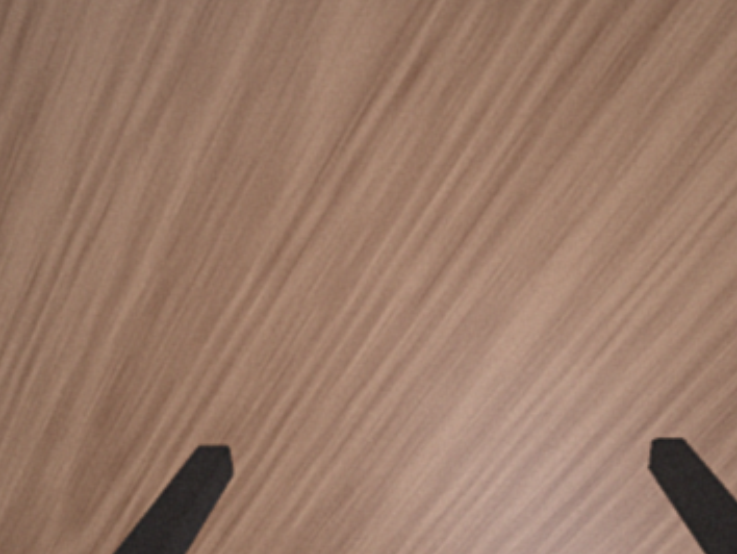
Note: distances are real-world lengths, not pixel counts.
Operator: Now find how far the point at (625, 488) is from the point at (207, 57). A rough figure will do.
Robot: ~30 cm.
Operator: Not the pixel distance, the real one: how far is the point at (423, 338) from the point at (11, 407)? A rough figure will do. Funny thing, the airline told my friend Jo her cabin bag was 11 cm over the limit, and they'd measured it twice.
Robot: ~23 cm.
